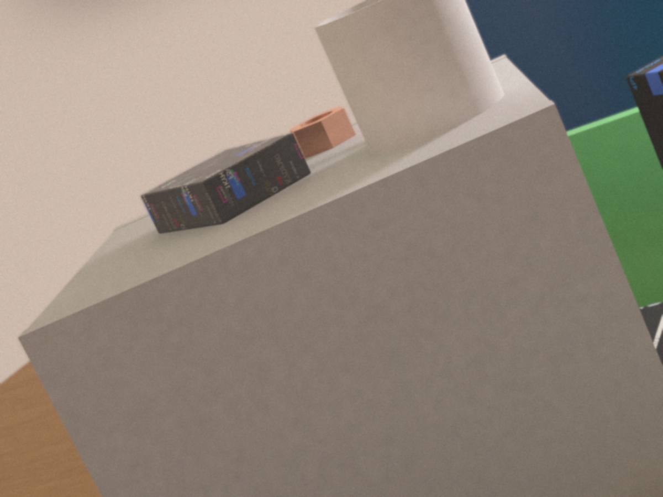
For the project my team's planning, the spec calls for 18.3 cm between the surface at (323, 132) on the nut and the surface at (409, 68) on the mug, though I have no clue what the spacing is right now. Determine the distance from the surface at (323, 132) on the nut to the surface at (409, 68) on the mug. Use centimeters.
14.9
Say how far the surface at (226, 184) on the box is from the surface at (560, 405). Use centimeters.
23.6
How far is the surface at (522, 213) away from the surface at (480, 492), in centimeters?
16.2
